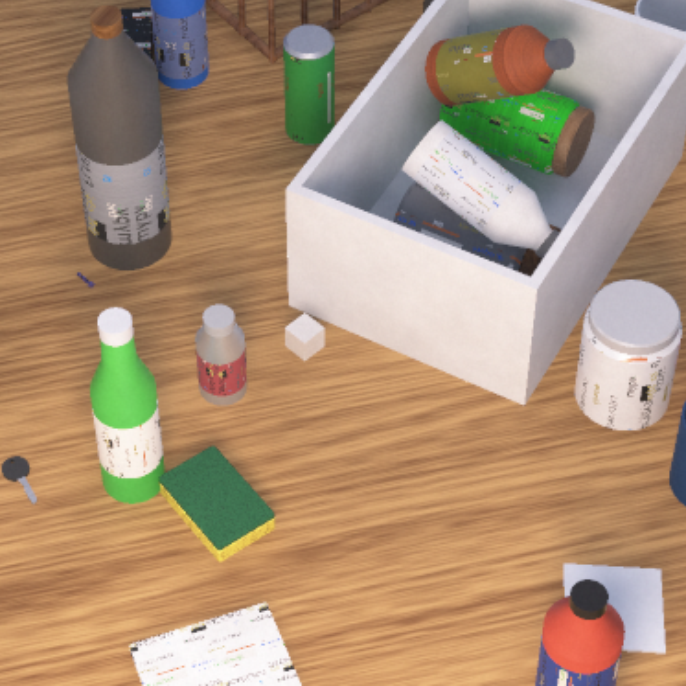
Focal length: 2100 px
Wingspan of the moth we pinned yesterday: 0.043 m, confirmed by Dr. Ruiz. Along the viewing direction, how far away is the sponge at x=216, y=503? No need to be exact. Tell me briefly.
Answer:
The z-distance from the camera to the sponge at x=216, y=503 is 1.9 m.
